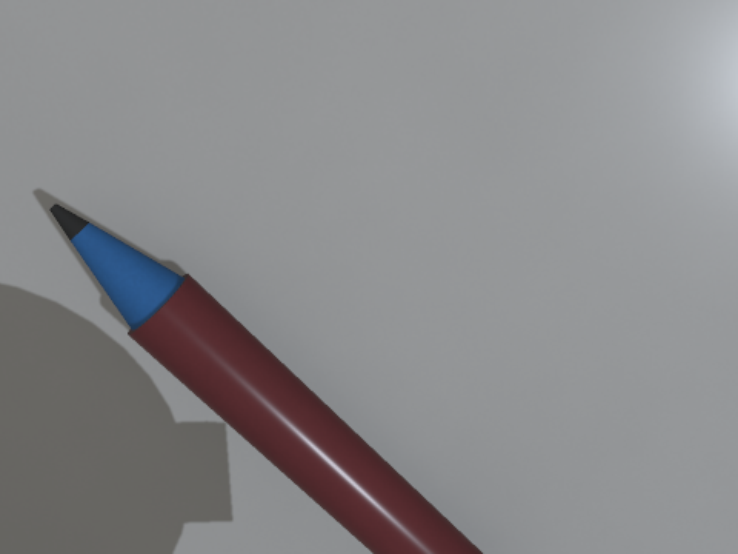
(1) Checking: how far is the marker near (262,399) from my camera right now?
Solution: Relative to the camera, the marker near (262,399) sits at a depth of 14.7 centimeters.
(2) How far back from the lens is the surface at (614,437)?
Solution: The distance between the lens and the surface at (614,437) is 16.8 centimeters.
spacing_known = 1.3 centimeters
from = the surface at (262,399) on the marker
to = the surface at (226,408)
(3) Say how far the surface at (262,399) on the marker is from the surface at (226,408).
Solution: The straight-line distance between the surface at (262,399) on the marker and the surface at (226,408) is 1.3 centimeters.
